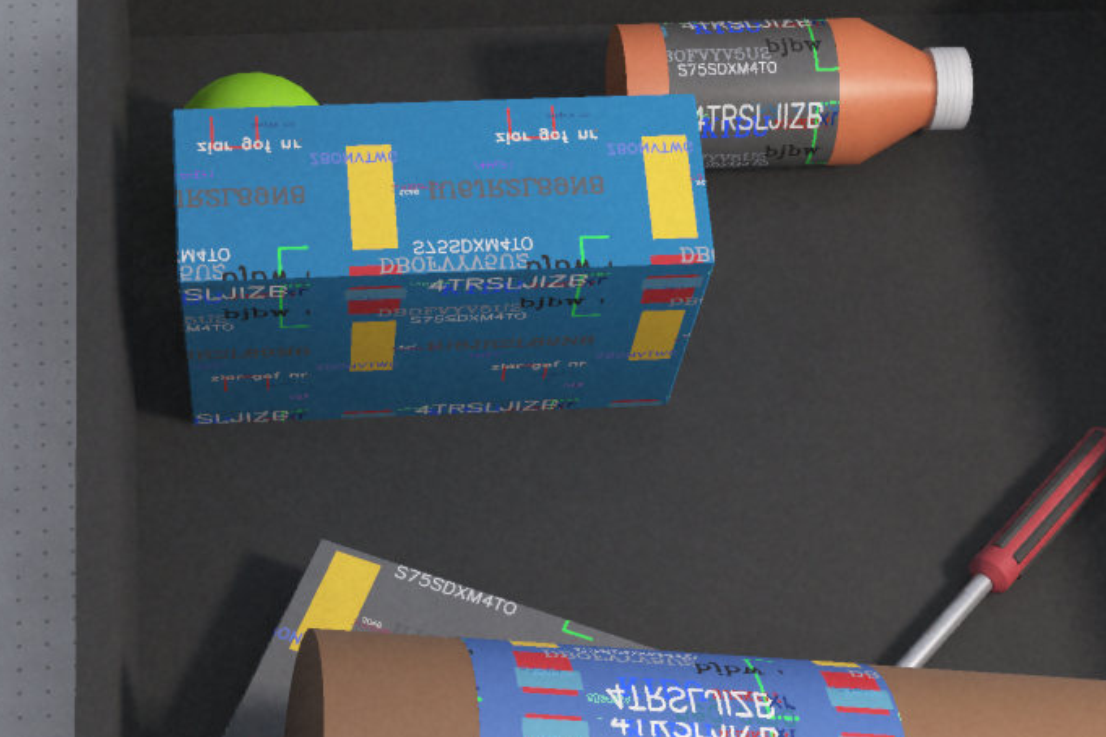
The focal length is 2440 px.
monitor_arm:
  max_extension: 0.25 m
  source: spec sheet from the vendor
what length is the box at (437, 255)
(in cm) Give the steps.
Depth ≈ 74.2 cm
Edge pixels: (177, 267), (712, 246)
Size in pixels = sqrt((712 - 177)^2 + (267 - 246)^2) = 535 px
Physical size = depth * size in pixels / focal length = 74.2 * 535 / 2440 = 16.3 cm
